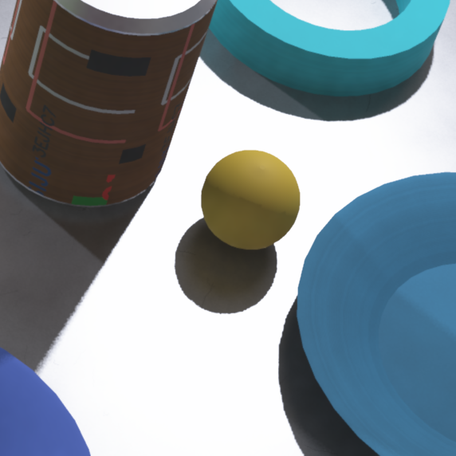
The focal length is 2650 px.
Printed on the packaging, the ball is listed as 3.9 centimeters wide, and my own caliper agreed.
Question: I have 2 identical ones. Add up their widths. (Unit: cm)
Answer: 7.8

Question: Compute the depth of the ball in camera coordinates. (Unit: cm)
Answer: 103.6

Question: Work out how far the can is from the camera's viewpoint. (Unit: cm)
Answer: 98.9

